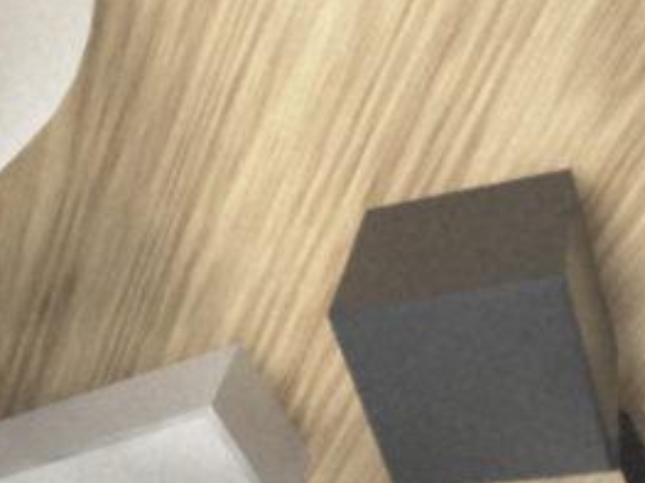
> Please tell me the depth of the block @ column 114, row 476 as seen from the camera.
0.16 meters
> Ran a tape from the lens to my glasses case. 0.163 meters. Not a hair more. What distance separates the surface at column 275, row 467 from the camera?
0.161 meters
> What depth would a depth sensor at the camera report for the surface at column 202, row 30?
0.141 meters
